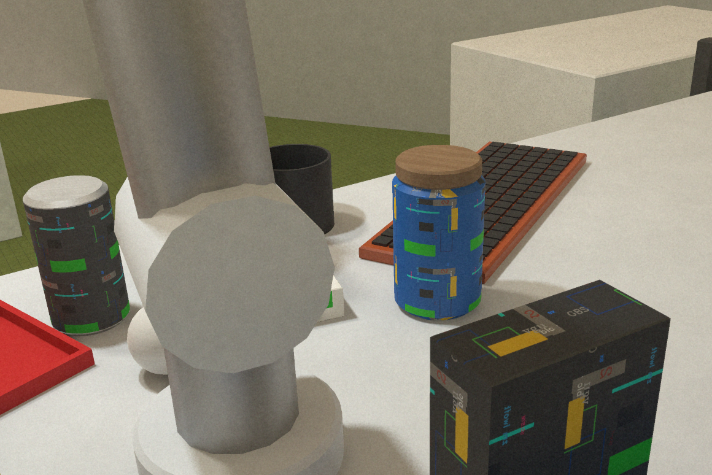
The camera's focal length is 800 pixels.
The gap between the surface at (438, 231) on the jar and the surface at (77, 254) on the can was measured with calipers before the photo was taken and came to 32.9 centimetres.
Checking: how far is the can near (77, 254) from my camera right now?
about 72.8 centimetres
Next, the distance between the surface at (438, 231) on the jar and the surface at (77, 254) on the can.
32.9 centimetres
